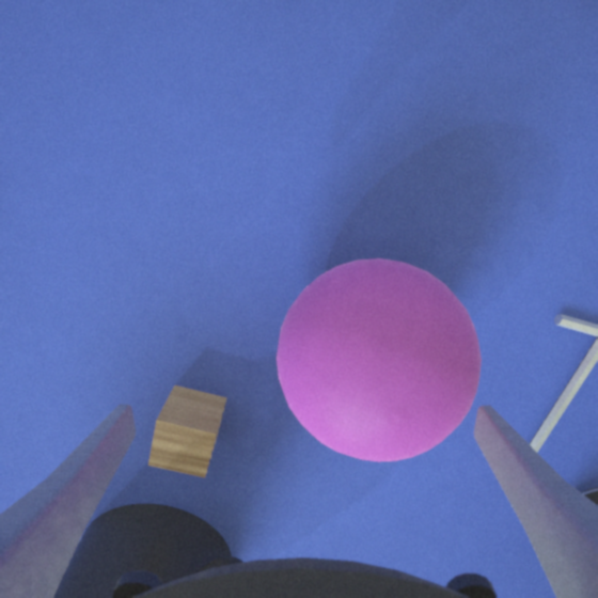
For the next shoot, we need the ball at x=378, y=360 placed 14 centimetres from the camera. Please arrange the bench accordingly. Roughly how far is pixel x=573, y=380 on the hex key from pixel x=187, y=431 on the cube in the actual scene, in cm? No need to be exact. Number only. 17
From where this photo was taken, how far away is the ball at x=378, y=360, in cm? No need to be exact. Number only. 11
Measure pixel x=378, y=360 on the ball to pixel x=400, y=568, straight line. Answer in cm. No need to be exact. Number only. 18
